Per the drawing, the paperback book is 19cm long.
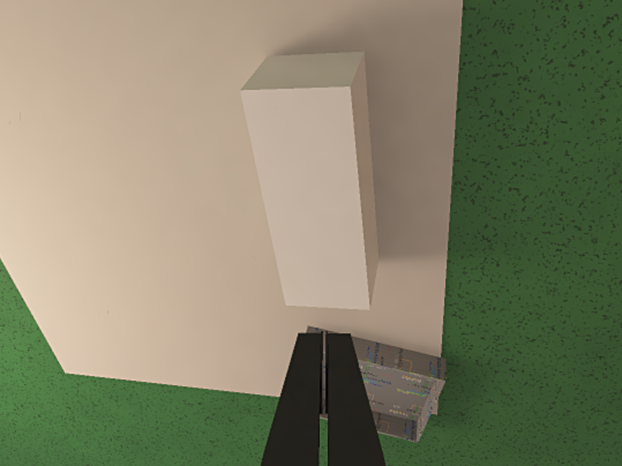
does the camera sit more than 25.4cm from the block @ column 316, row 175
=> Yes
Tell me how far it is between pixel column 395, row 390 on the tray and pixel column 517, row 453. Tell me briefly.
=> Roughly 14.6cm.
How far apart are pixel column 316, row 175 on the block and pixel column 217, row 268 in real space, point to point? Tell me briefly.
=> 17.5cm or so.
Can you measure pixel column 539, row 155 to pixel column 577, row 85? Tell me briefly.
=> Straight line: 4.8cm.
